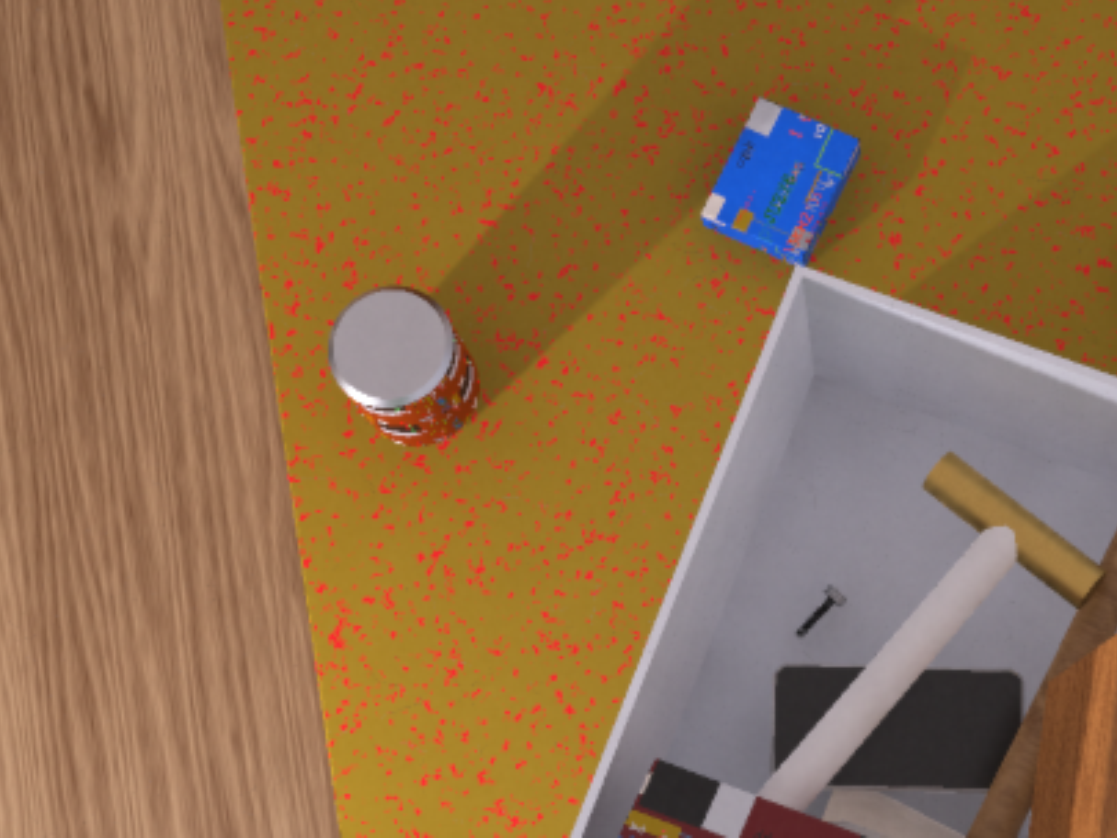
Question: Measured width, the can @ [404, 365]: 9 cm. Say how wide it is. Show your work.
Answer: Actual size ~ 9.0 cm (from the question)
There's nothing to calculate: the width is 9.0 cm.
